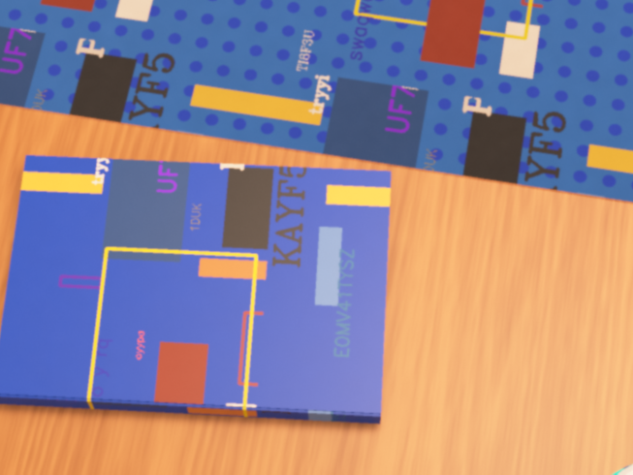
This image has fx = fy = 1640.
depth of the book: 73.4 centimetres
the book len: 16.9 centimetres
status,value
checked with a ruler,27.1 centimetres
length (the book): 27.1 centimetres
